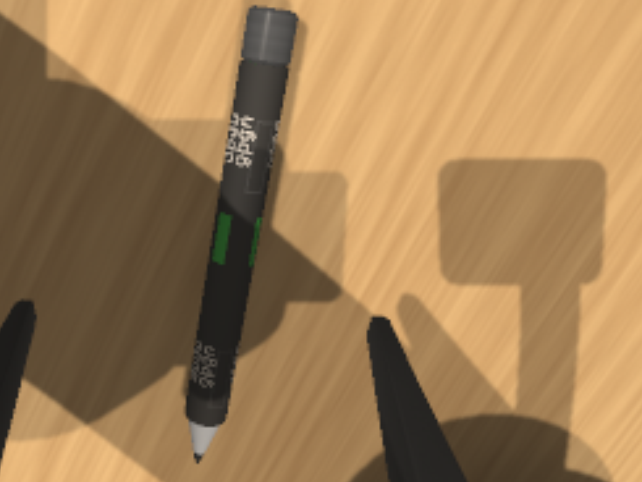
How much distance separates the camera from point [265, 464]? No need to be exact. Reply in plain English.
The camera is separated from point [265, 464] by 8 inches.
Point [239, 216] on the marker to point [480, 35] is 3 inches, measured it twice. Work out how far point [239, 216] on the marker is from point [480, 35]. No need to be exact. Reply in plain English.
From point [239, 216] on the marker to point [480, 35] it is 3 inches.
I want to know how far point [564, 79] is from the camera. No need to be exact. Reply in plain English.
In camera coordinates, point [564, 79] has a depth of 7 inches.
